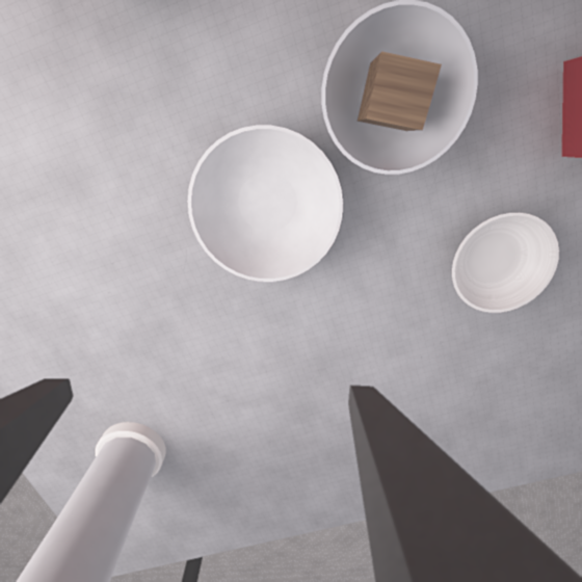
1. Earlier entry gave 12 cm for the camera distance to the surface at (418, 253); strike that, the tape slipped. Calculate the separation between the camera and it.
42.8 cm
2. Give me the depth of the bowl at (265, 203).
40.4 cm
